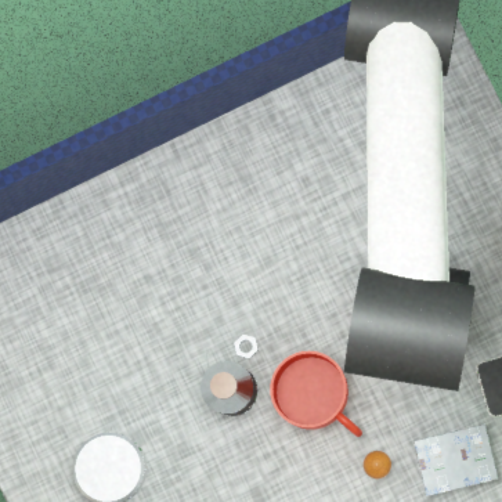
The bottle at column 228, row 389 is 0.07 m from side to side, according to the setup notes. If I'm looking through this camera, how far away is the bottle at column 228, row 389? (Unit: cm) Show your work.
Real size ~ 7.0 cm (as stated)
Opposite edges: (203, 376), (255, 401)
Size in the image = sqrt((255 - 203)**2 + (401 - 376)**2) = 58 px
Focal length ~ 2160 px
Distance = focal length * real size / size in the image = 2160 * 7.0 / 58 = 260.7 cm
